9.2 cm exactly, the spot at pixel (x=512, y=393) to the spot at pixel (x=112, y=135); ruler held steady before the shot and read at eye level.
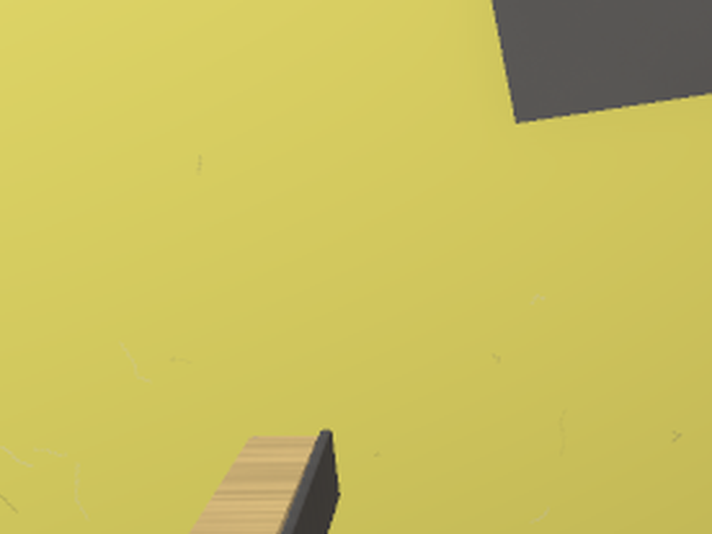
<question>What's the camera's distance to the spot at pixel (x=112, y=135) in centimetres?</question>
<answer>19.3 cm</answer>
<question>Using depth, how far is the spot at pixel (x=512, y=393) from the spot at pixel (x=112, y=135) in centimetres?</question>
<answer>9.2 cm</answer>
